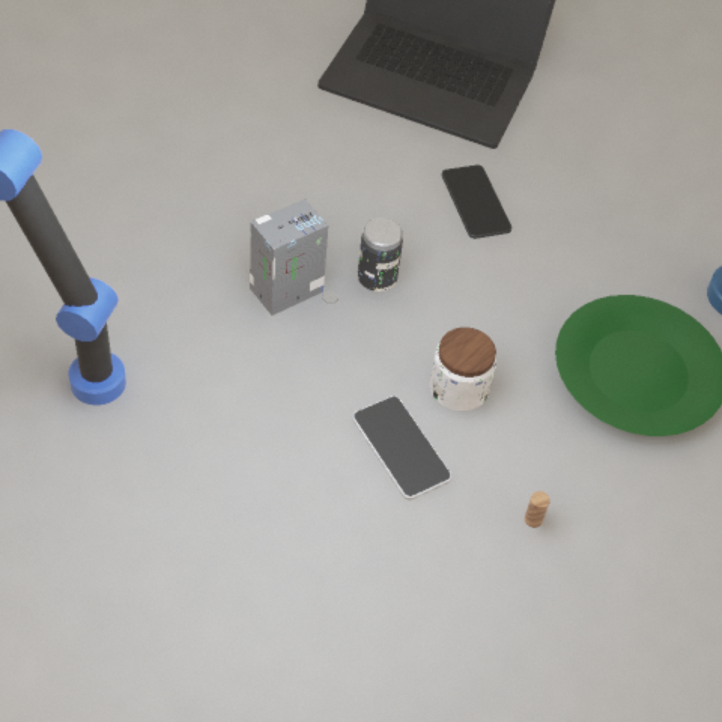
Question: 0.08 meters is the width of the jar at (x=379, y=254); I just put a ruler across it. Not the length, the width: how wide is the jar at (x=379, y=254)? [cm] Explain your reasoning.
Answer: Actual size ≈ 8.0 cm, as given
There's nothing to calculate: the width is 8.0 cm.
